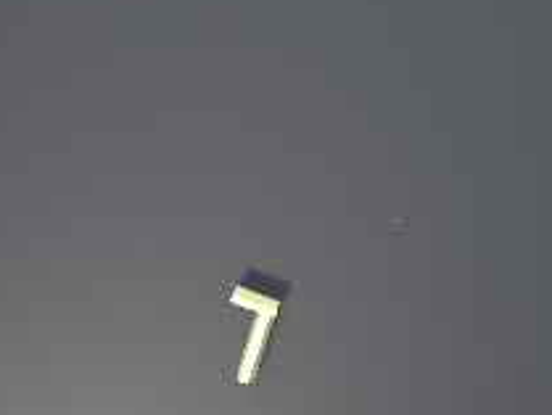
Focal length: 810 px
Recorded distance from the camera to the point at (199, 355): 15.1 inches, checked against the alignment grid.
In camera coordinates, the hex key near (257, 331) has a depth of 14.1 inches.
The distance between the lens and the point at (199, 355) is 15.1 inches.
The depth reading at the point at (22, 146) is 14 inches.
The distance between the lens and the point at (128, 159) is 13.5 inches.
